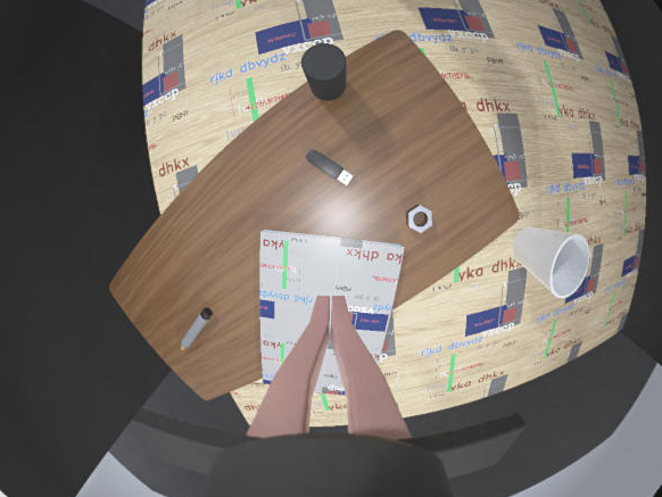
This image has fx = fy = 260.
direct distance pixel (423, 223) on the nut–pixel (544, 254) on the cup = 142 mm
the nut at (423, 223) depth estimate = 266 mm
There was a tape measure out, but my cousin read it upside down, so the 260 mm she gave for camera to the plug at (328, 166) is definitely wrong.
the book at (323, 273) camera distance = 283 mm
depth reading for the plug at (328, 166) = 253 mm
